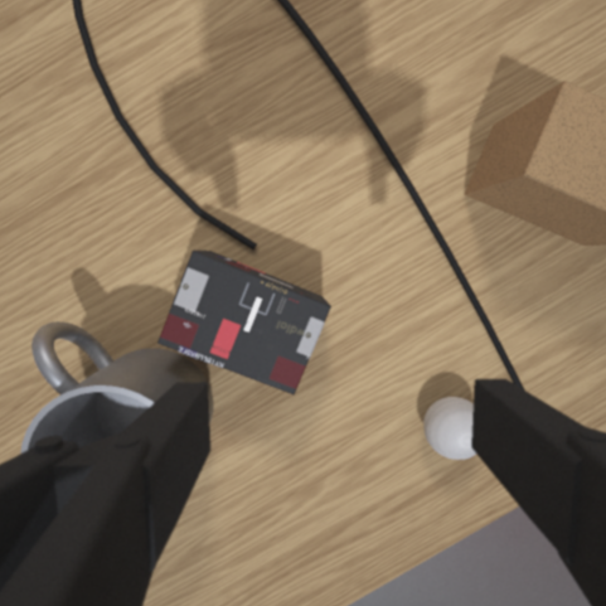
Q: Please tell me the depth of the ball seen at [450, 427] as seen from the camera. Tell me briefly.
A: Looks like 25.8 cm.
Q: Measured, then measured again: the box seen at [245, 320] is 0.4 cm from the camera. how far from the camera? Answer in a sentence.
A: 0.4 cm can't be right. It looks like about 22.6 cm.
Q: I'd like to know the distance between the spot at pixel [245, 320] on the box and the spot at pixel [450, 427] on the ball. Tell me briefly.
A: 14.4 cm
